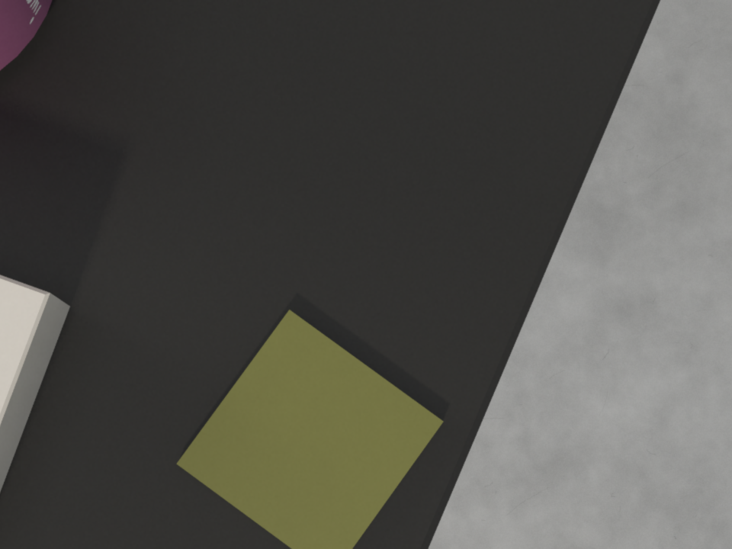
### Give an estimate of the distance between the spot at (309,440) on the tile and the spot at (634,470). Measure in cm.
94.2 cm

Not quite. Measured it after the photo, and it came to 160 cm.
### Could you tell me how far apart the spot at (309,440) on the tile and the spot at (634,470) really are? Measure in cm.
160 cm

